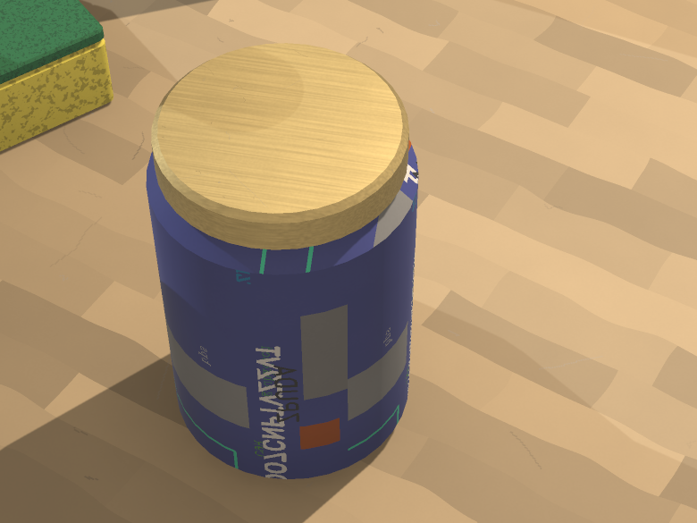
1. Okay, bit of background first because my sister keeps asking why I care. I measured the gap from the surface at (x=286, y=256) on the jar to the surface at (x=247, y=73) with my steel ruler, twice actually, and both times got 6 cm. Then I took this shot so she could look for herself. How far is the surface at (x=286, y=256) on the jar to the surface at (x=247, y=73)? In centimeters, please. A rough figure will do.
6 cm.
